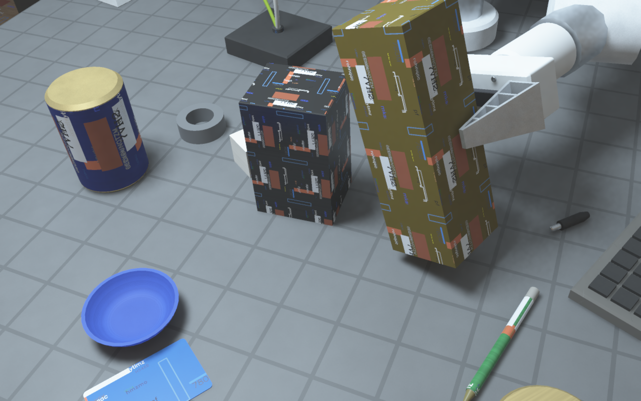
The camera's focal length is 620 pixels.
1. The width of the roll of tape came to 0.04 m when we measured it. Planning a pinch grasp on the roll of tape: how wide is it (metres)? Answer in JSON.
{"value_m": 0.04}
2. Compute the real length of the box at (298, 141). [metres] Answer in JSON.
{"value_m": 0.111}
